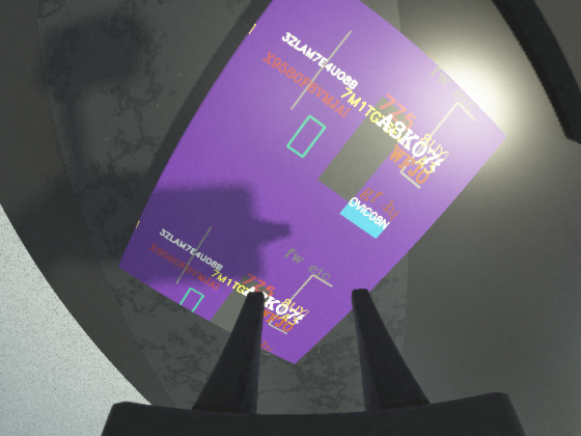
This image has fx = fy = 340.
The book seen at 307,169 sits 17 cm from the camera.
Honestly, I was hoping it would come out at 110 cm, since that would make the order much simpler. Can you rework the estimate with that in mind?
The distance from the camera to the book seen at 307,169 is 17 cm.
